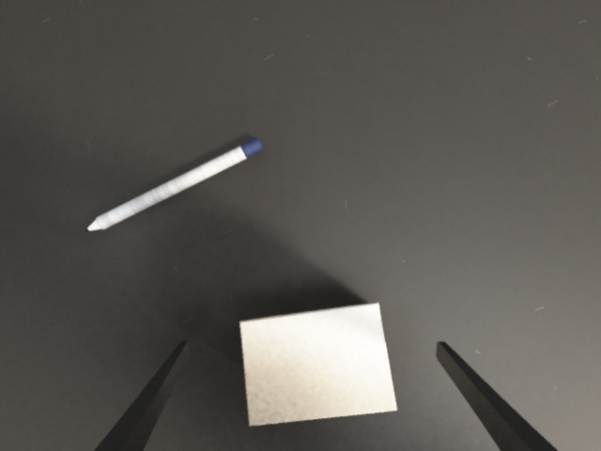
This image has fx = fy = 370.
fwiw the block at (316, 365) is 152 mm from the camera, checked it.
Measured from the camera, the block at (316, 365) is 152 mm away.
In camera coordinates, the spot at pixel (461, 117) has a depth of 235 mm.
